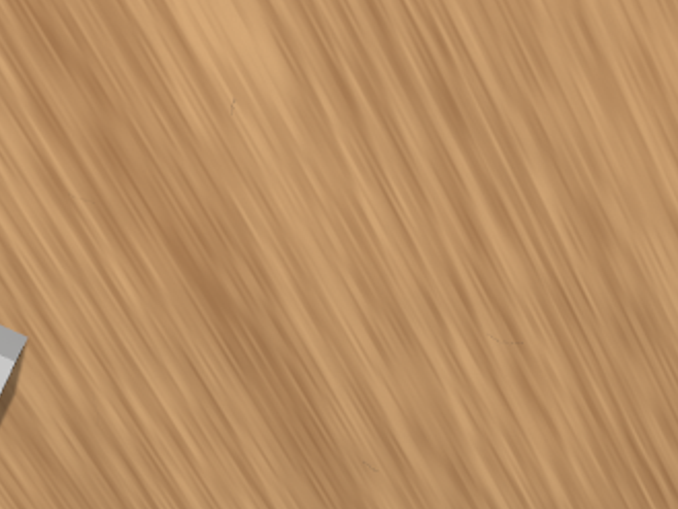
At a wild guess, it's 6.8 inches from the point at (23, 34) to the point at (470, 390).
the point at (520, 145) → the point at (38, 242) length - 6.9 inches
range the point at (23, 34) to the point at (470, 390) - 8.2 inches
